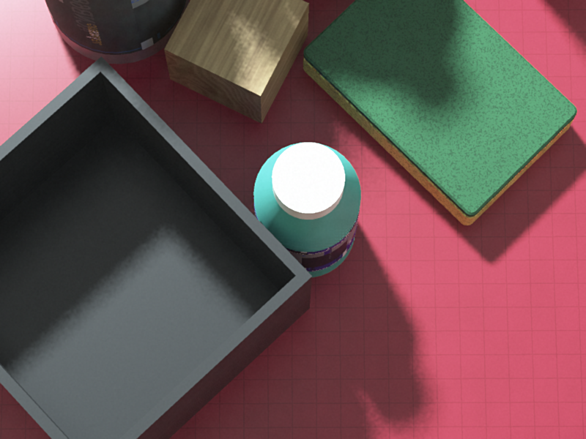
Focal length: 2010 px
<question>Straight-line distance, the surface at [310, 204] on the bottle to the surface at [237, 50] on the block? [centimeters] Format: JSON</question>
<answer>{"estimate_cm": 10.5}</answer>
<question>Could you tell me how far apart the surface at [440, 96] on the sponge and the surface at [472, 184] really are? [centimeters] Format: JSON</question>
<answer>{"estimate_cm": 4.4}</answer>
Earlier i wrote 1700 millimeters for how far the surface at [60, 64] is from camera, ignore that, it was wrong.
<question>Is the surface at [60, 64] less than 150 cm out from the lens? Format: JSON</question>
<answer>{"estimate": true}</answer>
